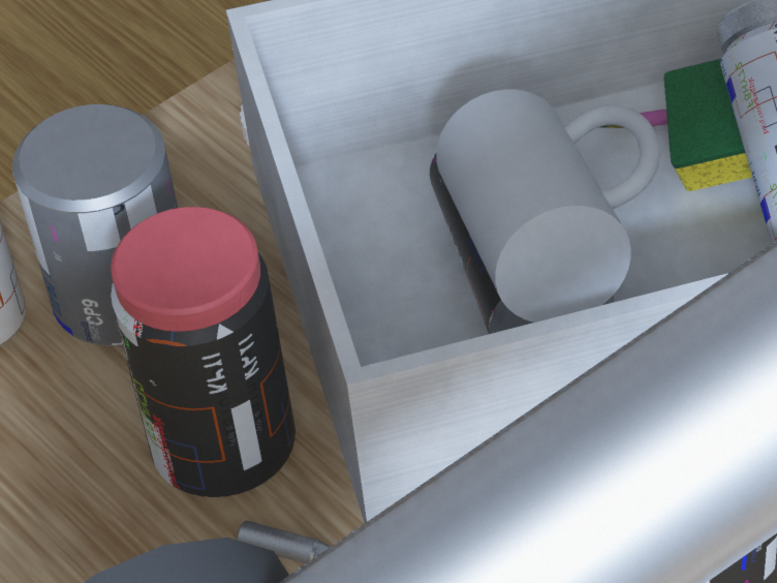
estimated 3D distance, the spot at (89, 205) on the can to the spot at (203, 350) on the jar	120 millimeters
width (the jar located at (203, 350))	69 millimeters
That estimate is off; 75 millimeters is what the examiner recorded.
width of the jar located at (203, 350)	75 millimeters
